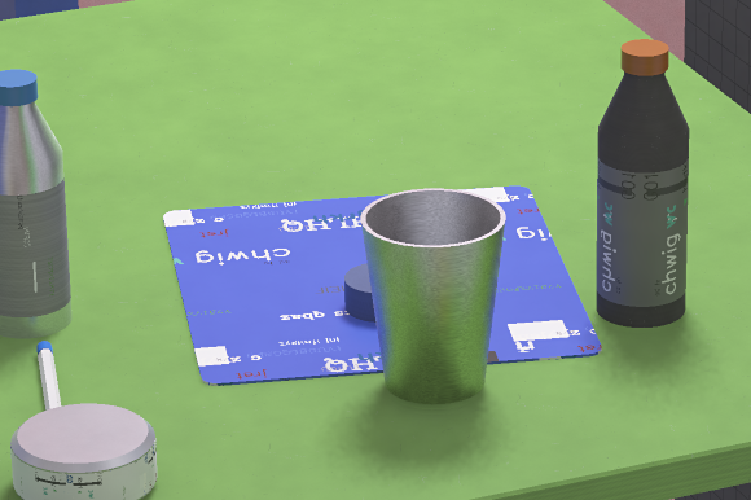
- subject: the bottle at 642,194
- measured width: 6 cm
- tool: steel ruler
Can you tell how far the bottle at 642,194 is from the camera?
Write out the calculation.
Physical span: about 6.0 cm (as stated)
Edges: (597, 182), (687, 183)
Span in pixels = sqrt((687 - 597)^2 + (183 - 182)^2) = 90 px
Focal length: about 3790 px
Distance from the camera = focal length * physical span / span in pixels = 3790 * 6.0 / 90 = 252.7 cm
